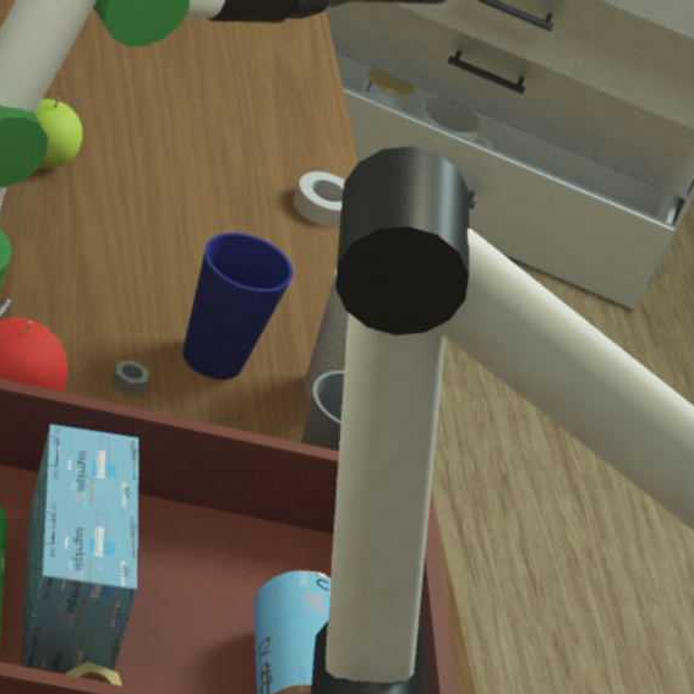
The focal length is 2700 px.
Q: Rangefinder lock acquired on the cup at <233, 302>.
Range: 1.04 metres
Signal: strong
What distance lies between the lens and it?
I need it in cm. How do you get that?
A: Distance = 104.0 cm (given)
So the depth is 104.0 cm.
